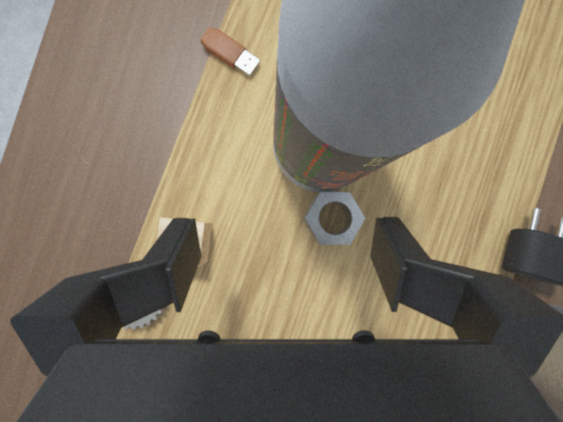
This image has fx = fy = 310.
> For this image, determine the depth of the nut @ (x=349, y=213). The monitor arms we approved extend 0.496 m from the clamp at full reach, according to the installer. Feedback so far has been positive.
about 0.197 m
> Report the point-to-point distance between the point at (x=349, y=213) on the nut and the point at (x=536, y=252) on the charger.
about 0.115 m
